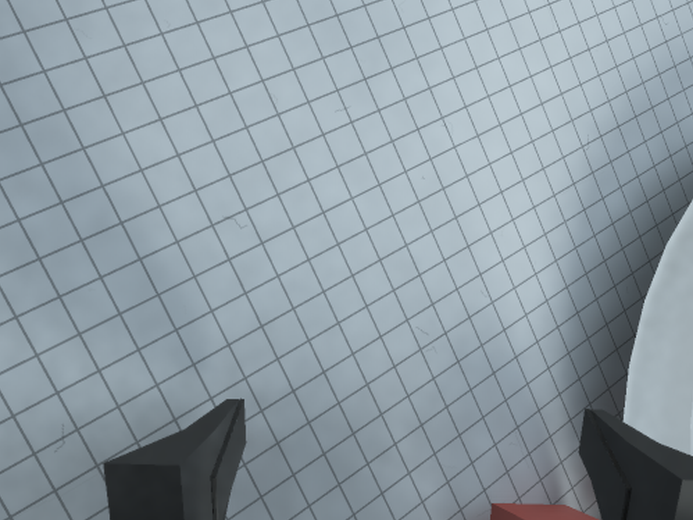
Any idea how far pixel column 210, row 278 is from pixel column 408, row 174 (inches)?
About 3 in apart.

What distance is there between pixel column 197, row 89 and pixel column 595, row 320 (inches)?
6 in

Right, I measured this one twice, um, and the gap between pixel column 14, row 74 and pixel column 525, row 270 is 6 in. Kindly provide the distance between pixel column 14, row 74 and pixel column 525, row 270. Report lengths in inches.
6 in

